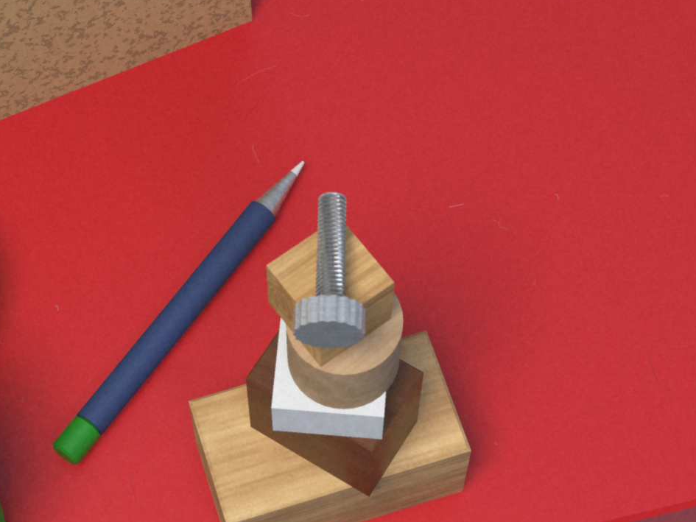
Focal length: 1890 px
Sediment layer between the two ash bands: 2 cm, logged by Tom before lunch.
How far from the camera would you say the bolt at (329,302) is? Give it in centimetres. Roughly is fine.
50 cm
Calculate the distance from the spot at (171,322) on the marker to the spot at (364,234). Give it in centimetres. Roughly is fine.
8 cm
